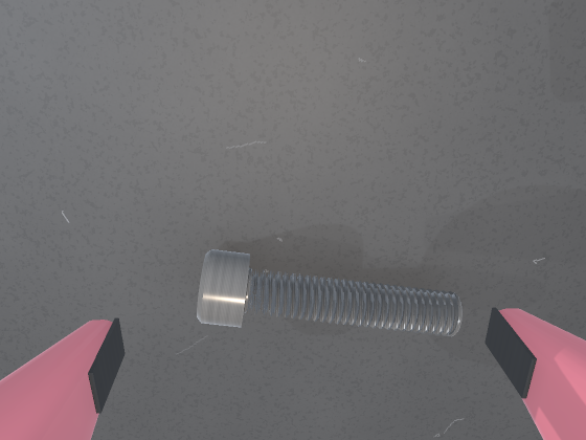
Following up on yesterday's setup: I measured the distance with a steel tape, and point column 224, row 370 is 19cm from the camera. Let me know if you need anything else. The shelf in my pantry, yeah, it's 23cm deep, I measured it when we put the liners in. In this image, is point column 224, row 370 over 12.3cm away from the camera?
yes

